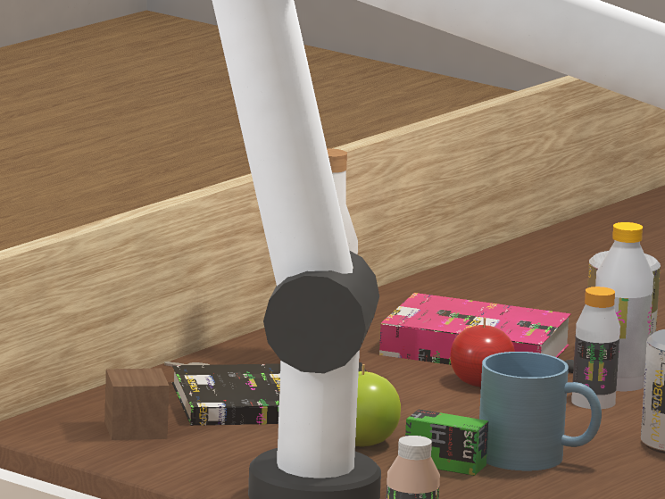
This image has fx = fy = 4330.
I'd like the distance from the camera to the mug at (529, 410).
approximately 4.15 meters
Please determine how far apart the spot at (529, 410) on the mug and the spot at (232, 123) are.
approximately 3.84 meters
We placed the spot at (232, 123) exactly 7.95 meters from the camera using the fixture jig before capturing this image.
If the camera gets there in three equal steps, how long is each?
2.65 meters
